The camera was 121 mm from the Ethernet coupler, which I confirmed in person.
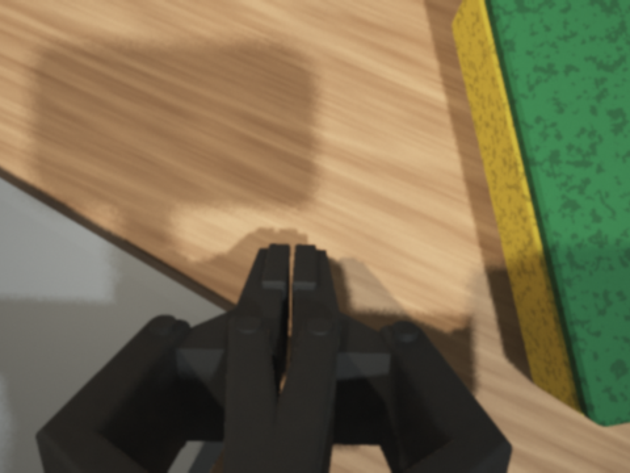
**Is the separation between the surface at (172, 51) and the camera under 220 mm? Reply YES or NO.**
YES

